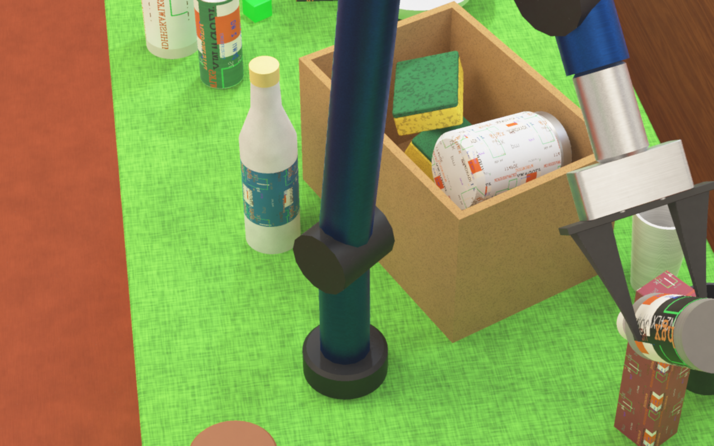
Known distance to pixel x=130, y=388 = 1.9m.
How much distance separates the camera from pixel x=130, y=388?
1.9m.
